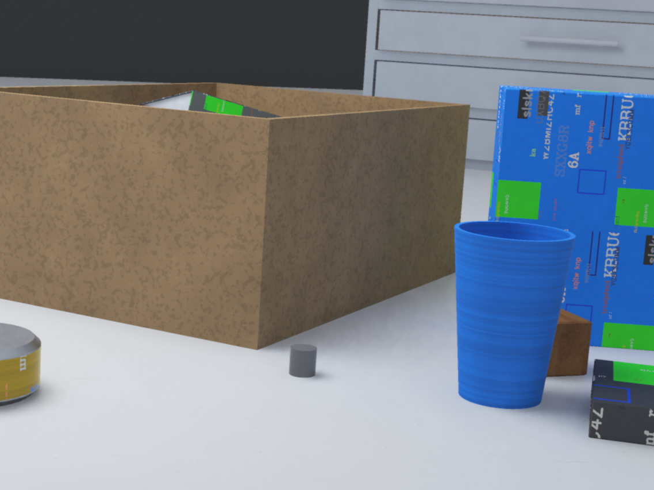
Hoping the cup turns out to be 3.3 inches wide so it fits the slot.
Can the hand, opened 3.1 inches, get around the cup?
Yes.
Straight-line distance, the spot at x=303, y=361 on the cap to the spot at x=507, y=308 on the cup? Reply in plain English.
Measured point to point, the spot at x=303, y=361 on the cap and the spot at x=507, y=308 on the cup are 5.8 inches apart.
